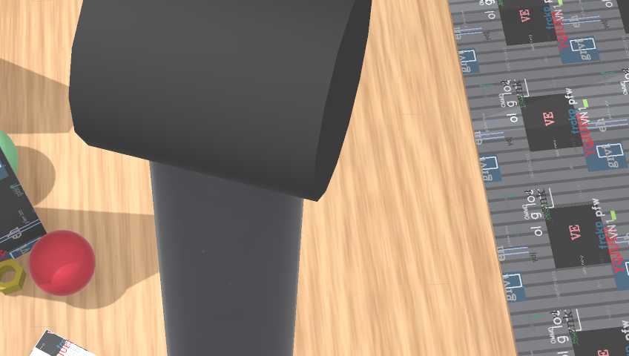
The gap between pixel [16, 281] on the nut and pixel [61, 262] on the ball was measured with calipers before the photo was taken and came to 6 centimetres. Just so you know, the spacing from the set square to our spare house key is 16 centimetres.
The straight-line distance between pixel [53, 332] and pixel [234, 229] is 47 centimetres.
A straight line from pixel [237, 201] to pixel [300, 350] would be 47 centimetres long.
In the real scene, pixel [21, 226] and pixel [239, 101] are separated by 56 centimetres, point to point.
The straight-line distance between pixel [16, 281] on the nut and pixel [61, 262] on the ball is 6 centimetres.
